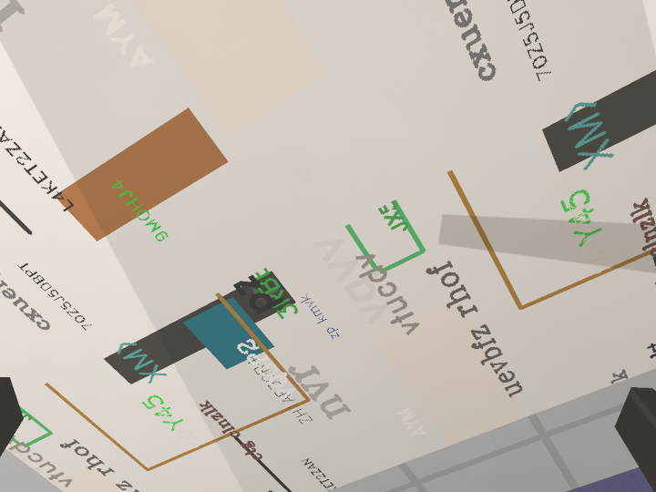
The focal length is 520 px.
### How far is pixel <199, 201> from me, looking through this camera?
153 millimetres

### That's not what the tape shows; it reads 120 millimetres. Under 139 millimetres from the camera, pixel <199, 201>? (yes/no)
yes

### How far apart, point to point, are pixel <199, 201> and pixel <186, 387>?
60 millimetres

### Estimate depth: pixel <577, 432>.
157 millimetres

